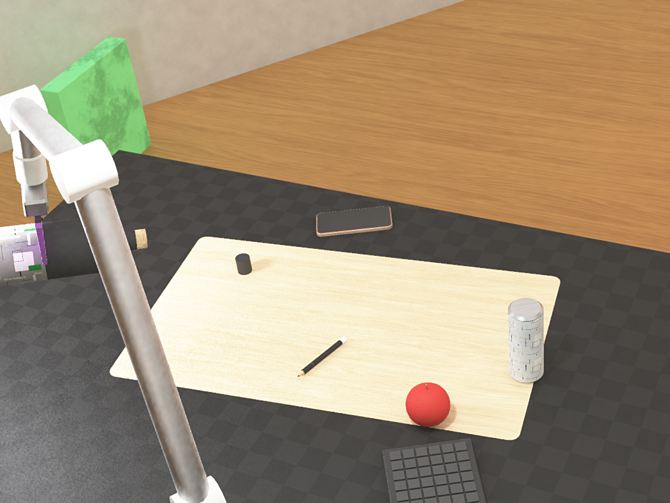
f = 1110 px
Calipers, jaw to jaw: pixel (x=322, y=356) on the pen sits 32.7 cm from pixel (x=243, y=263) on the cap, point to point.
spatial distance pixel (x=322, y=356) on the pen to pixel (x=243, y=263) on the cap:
32.7 cm.
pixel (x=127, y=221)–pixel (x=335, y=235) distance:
49.3 cm.
